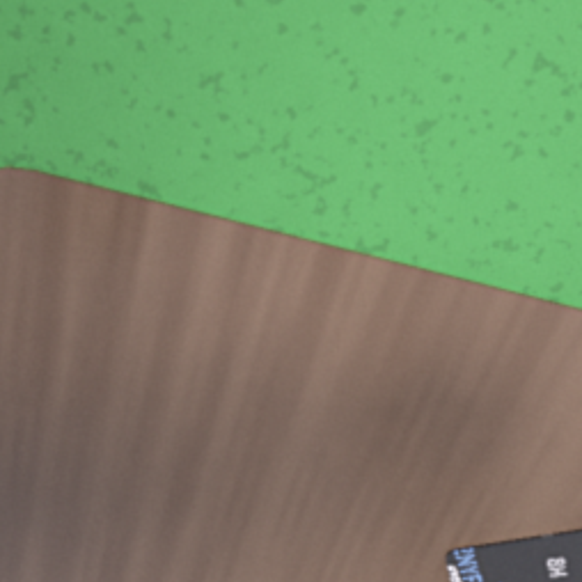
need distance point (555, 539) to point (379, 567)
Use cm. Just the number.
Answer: 4.2
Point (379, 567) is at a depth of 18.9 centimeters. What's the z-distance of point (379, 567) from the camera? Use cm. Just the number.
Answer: 18.9
